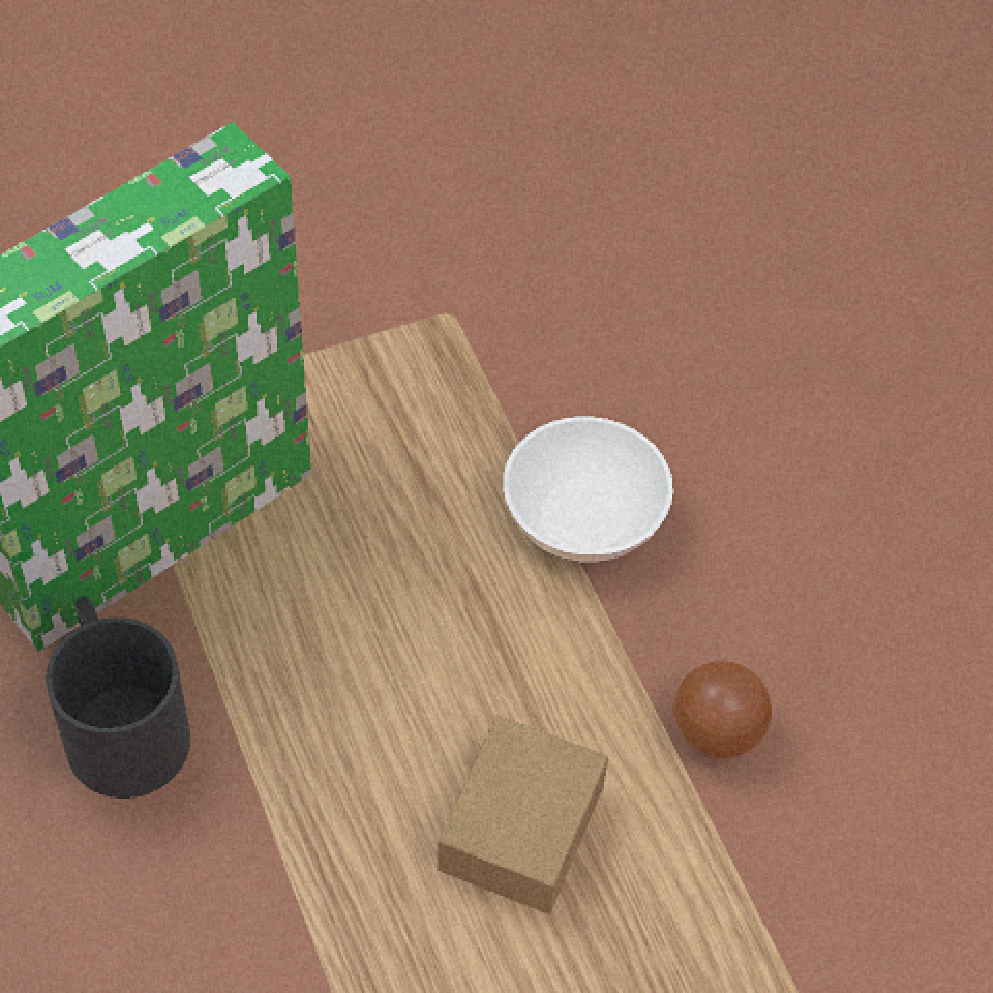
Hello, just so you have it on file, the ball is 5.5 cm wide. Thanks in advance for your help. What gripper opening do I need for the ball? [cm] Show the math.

Actual size = 5.5 cm (your figure)
There's nothing to calculate: the width is 5.5 cm.
